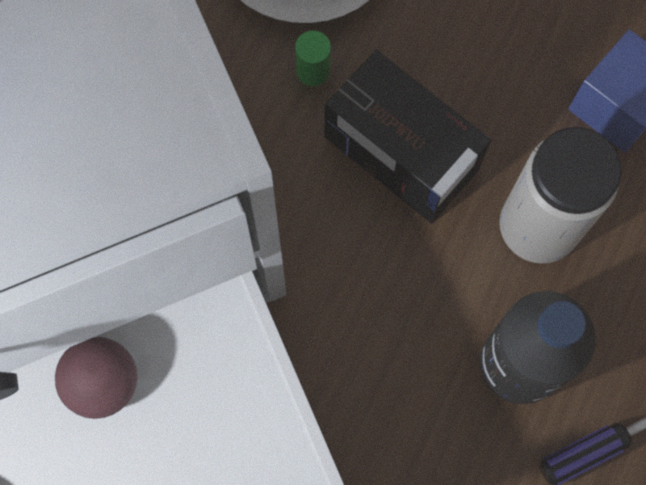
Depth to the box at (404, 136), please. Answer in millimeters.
892 millimeters.
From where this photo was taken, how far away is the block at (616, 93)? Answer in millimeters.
917 millimeters.
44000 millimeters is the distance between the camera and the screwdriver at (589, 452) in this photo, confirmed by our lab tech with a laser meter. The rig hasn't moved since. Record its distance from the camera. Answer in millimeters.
44000 millimeters can't be right. It looks like about 878 millimeters.
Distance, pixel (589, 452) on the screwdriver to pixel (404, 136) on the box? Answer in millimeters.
288 millimeters.
